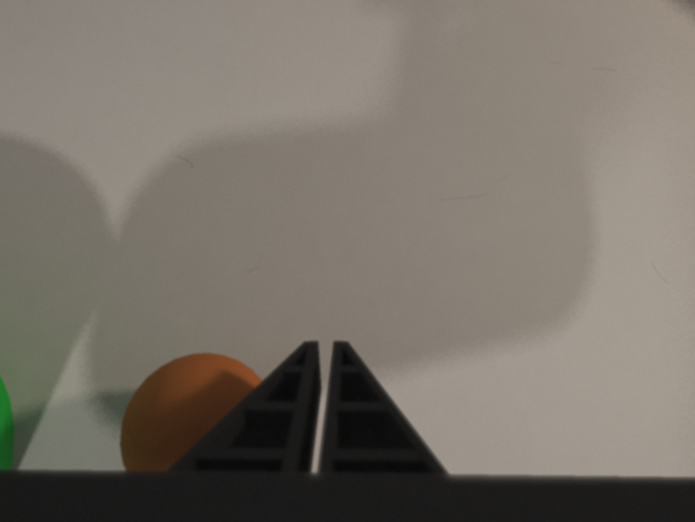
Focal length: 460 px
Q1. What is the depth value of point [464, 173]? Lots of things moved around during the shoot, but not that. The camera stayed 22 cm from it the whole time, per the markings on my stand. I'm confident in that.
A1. 22 cm

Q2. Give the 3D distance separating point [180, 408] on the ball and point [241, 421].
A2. 2.5 cm

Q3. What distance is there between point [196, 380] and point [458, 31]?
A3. 25.3 cm

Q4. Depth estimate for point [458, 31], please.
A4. 27.4 cm

